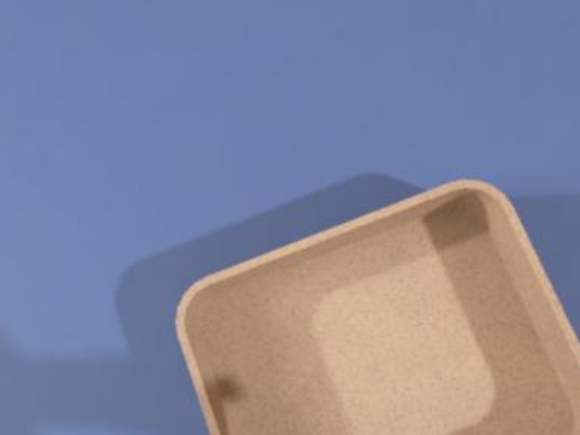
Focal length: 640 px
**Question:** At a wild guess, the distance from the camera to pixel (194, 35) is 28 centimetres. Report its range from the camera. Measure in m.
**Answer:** 0.293 m.

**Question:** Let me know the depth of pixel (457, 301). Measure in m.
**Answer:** 0.253 m.

